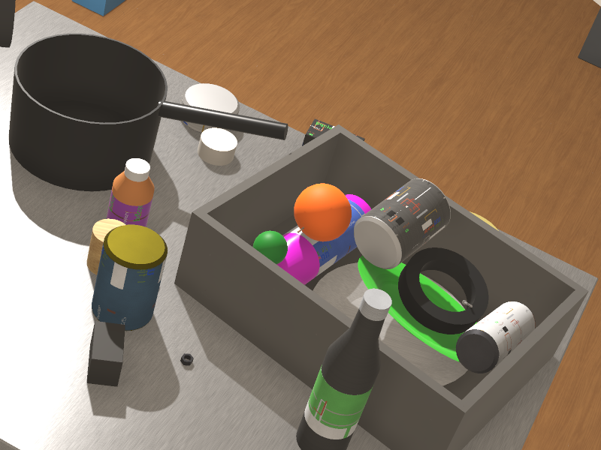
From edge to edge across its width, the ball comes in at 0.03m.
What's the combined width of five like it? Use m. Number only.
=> 0.15
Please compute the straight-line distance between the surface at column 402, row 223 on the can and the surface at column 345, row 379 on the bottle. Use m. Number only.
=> 0.2
